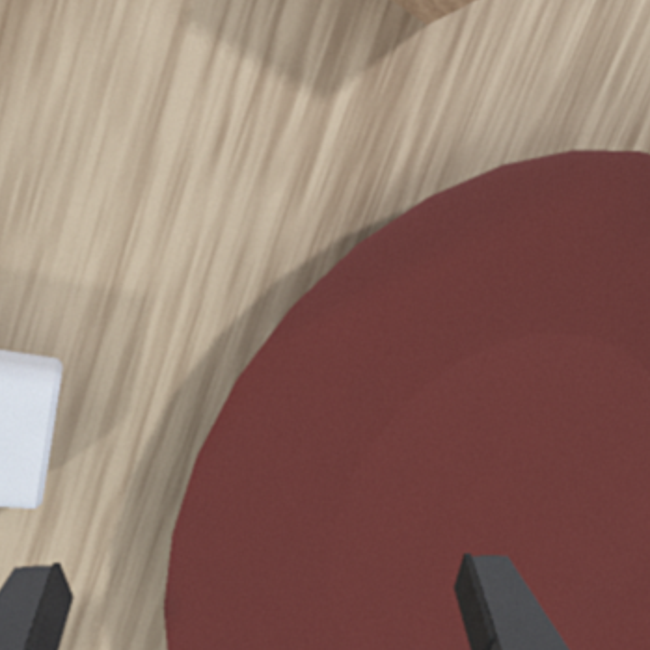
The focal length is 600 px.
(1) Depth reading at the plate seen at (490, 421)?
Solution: Close to 193 mm.
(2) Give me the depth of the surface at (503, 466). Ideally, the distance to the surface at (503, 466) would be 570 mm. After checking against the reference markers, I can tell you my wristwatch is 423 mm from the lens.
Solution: 199 mm or so.
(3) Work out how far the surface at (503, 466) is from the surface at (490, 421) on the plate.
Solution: That's roughly 18 mm.
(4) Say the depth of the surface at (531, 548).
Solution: Maybe 212 mm.
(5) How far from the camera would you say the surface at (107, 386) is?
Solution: 151 mm from the camera.
